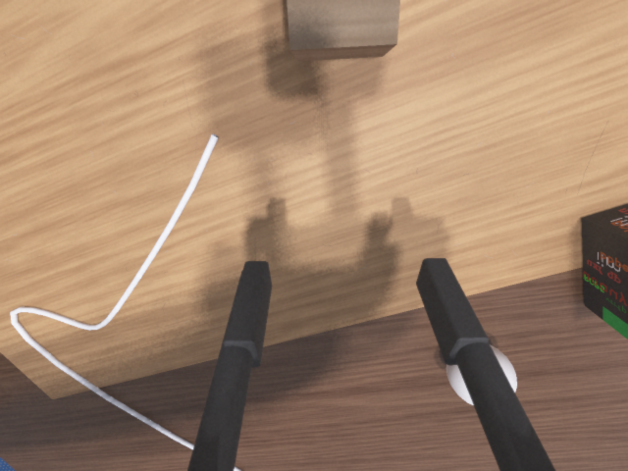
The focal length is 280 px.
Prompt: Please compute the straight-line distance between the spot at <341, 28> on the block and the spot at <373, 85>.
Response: 3.9 centimeters.

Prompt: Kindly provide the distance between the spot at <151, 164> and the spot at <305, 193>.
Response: 8.7 centimeters.

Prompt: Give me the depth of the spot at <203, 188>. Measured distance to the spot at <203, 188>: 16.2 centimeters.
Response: 16.2 centimeters.

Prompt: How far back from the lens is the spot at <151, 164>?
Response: 15.7 centimeters.

